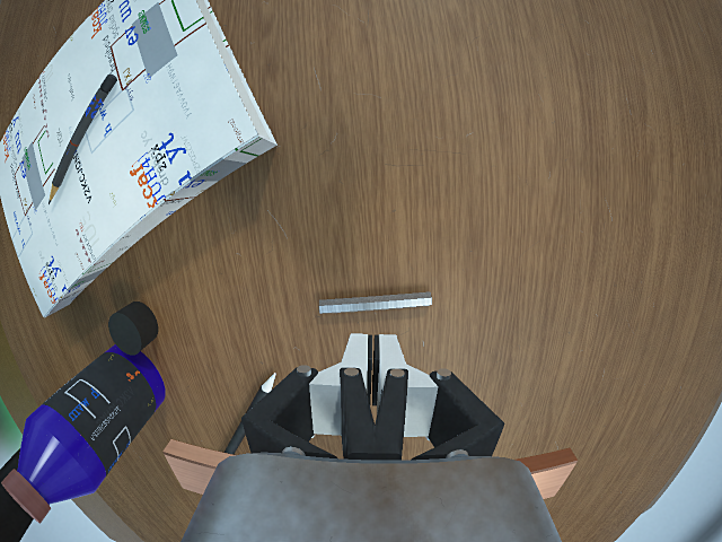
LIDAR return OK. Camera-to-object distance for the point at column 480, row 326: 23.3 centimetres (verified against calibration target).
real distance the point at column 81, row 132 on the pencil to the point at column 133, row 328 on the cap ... 16.3 centimetres
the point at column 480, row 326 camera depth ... 23.3 centimetres
